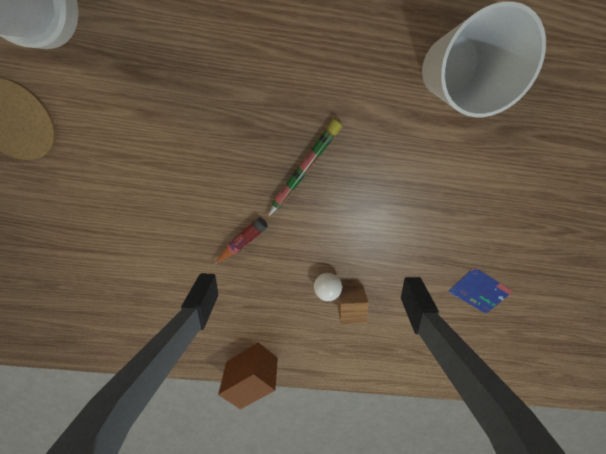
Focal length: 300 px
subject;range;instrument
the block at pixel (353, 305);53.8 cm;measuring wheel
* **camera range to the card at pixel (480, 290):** 58.8 cm
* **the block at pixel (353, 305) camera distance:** 53.8 cm
